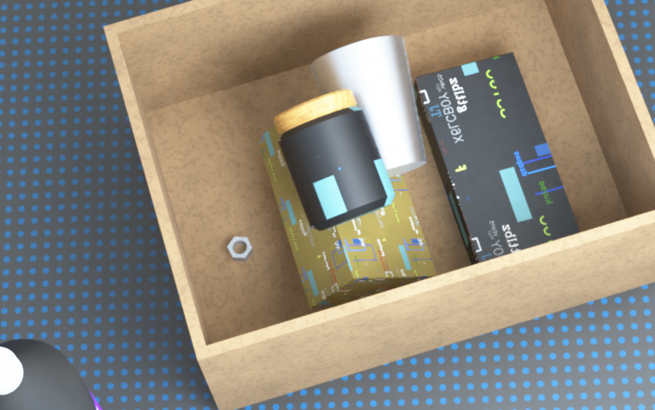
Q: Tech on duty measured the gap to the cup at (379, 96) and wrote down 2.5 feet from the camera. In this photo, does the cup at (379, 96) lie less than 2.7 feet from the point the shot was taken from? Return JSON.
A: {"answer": true}
